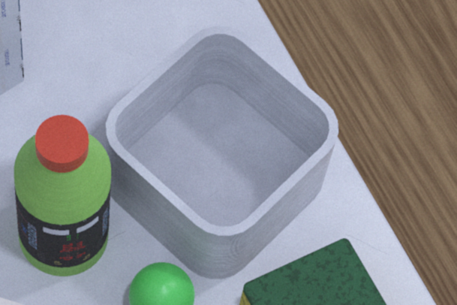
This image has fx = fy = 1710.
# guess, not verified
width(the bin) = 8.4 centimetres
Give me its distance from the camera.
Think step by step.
Real size: about 13.2 cm
Opposite edges: (142, 80), (294, 219)
Size in pixels = sqrt((294 - 142)^2 + (219 - 80)^2) = 206 px
Depth = focal length * real size / size in pixels = 1710 * 13.2 / 206 = 109.6 cm
